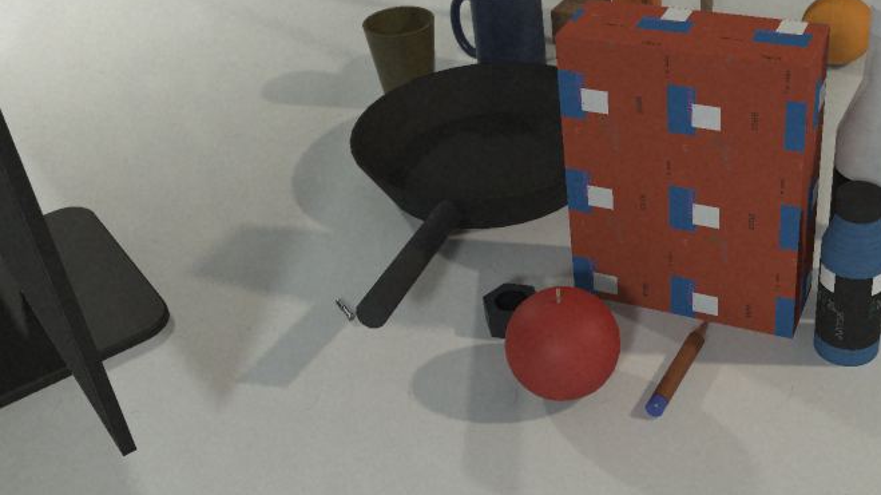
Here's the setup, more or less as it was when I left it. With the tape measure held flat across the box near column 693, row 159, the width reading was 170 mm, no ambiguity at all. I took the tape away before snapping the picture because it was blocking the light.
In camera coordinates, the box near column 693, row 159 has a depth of 716 mm.
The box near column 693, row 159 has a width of 170 mm.
